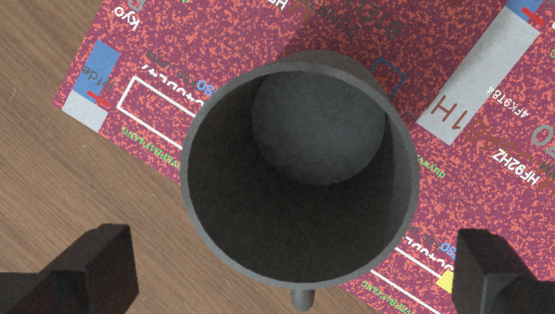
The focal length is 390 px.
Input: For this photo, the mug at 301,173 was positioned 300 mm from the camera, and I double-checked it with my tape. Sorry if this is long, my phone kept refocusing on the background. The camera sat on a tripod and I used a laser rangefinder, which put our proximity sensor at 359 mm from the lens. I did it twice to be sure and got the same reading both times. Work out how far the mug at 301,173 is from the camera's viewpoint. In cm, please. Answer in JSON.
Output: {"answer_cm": 30}
